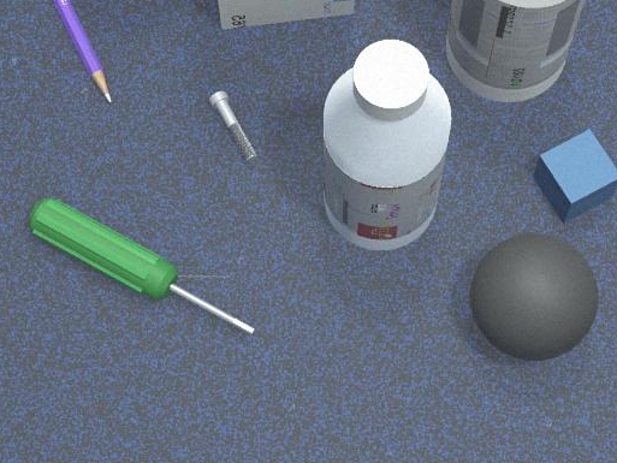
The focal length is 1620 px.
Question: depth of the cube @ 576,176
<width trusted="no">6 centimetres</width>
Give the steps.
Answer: True span: about 3.6 cm
Edges: (545, 195), (608, 156)
Apparent span = sqrt((608 - 545)^2 + (195 - 156)^2) = 74 px
Distance = focal length * true span / apparent span = 1620 * 3.6 / 74 = 78.8 cm
